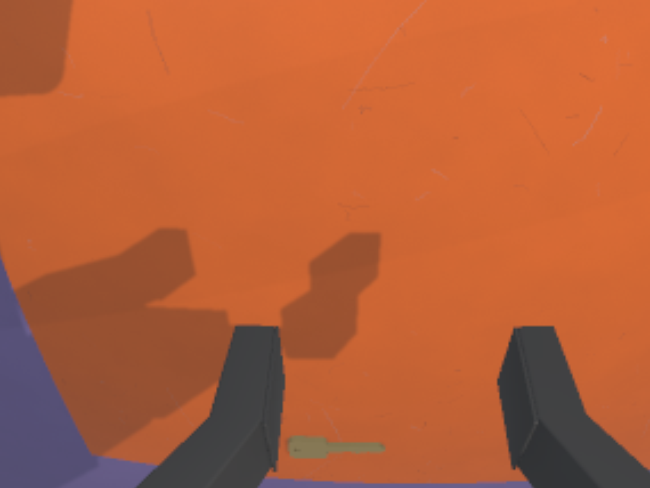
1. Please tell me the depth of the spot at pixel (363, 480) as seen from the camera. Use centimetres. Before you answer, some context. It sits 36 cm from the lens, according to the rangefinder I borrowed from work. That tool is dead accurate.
36 cm.
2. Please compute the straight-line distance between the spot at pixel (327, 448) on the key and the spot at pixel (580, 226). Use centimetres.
18.8 cm.
